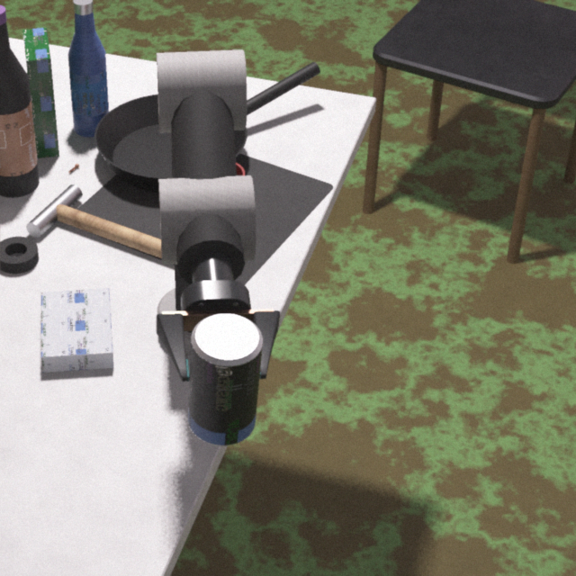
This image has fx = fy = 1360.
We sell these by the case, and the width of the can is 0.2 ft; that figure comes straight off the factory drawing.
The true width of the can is 0.2 ft.
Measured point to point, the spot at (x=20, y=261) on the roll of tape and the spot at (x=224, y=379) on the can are 2.4 ft apart.
